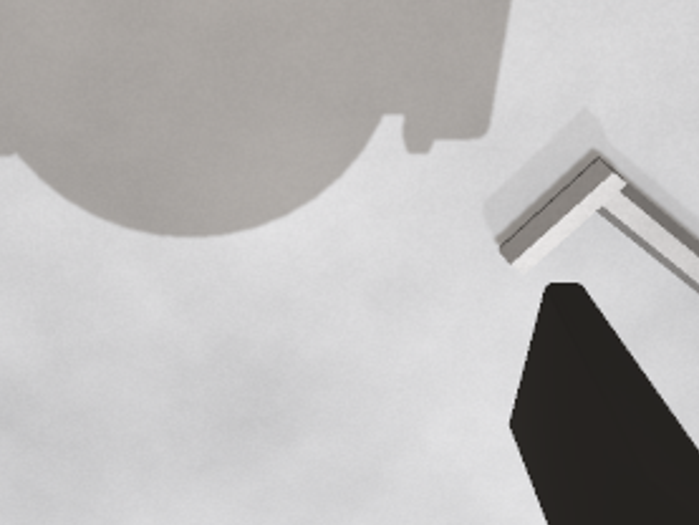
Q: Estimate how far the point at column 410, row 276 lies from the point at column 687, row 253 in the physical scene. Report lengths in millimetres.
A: About 54 millimetres
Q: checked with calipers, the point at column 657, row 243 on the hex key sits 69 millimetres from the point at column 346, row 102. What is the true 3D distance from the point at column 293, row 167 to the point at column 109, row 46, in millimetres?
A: About 43 millimetres
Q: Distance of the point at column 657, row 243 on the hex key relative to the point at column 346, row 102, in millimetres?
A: 69 millimetres
